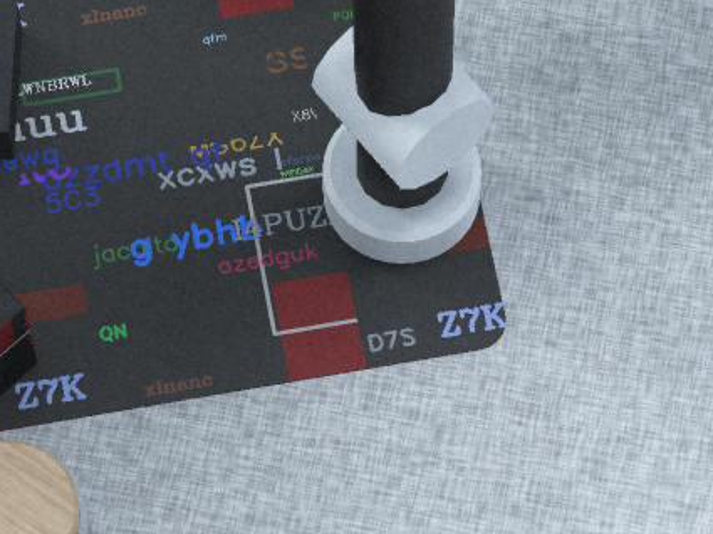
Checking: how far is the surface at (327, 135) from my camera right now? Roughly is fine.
197 cm
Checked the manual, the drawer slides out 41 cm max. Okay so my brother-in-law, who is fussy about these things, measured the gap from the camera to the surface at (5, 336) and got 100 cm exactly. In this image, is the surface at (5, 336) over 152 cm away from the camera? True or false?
false
